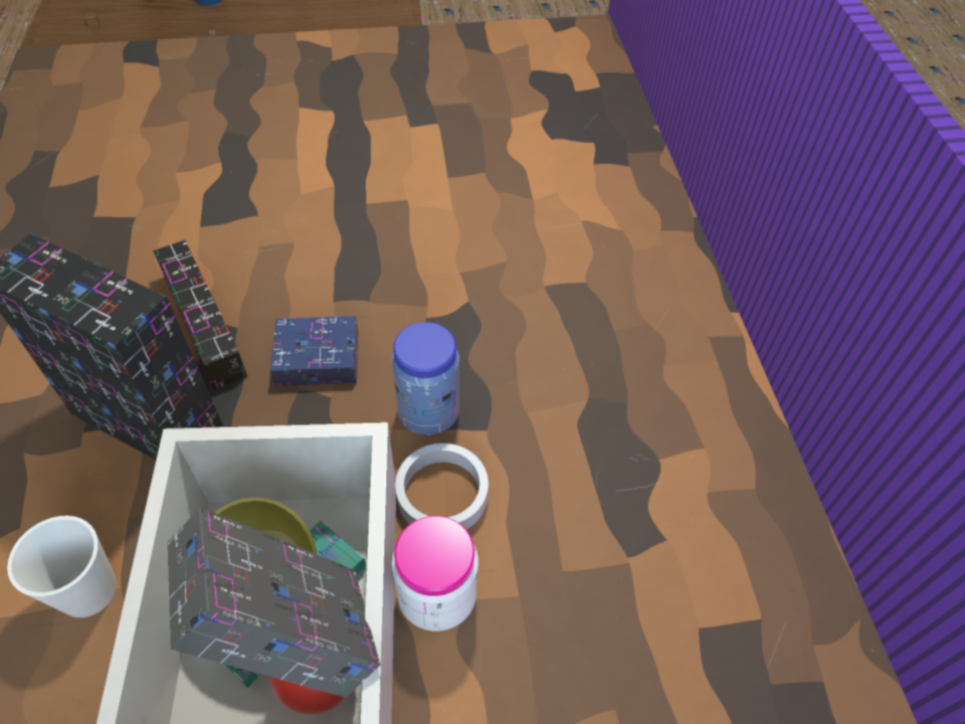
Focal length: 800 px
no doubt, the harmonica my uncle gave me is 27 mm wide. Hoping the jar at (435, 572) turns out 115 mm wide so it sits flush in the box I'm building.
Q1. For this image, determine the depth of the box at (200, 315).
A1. ~895 mm

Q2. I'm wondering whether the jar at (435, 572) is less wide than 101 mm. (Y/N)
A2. Y

